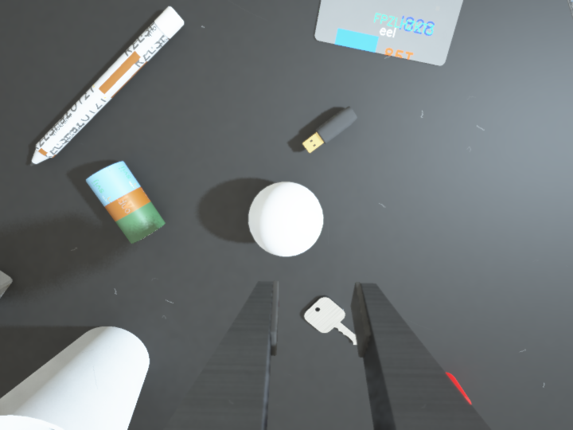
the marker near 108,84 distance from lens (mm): 202
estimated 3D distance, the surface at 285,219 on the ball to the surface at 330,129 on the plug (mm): 68
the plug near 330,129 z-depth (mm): 210
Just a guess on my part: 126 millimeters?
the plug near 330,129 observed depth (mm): 210
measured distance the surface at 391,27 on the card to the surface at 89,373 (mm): 292
